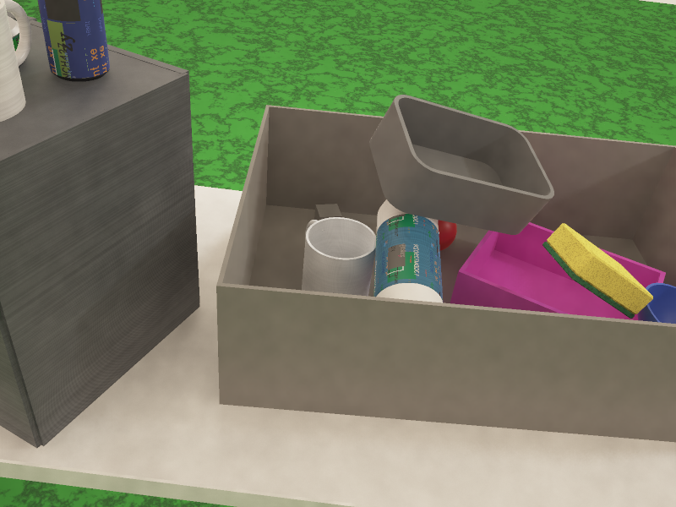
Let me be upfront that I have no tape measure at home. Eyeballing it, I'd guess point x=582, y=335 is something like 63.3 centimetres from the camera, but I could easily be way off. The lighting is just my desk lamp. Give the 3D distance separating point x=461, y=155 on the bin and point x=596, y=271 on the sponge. approx. 27.5 centimetres
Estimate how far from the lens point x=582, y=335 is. approx. 62.4 centimetres
